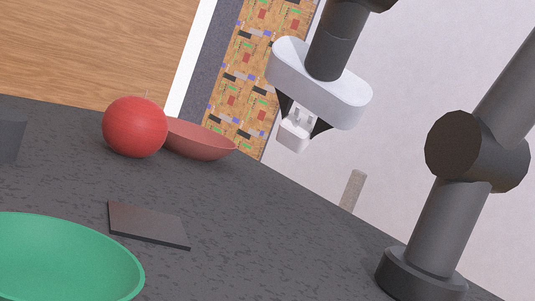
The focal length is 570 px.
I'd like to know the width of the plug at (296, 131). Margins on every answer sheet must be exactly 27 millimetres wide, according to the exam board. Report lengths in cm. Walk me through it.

Depth ≈ 79.1 cm
Edge pixels: (281, 120), (312, 139)
Apparent size = sqrt((312 - 281)^2 + (139 - 120)^2) = 36 px
True size = depth * apparent size / focal length = 79.1 * 36 / 570 = 5.0 cm
